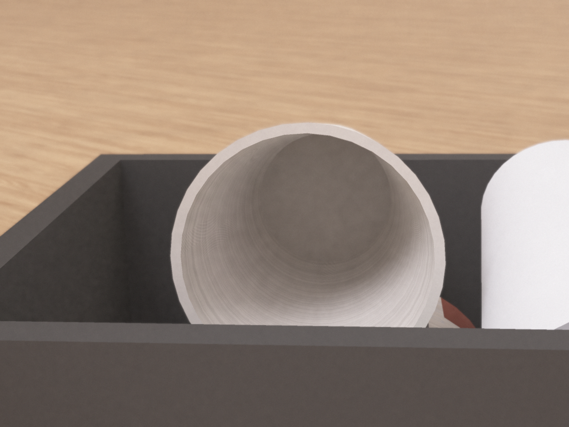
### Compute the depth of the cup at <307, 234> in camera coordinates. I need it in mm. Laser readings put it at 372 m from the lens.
About 372 mm, going by the photo. Is 372 m a typo?

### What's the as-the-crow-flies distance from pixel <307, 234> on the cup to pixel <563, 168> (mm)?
Approx. 102 mm.

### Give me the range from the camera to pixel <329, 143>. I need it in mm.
Approx. 364 mm.

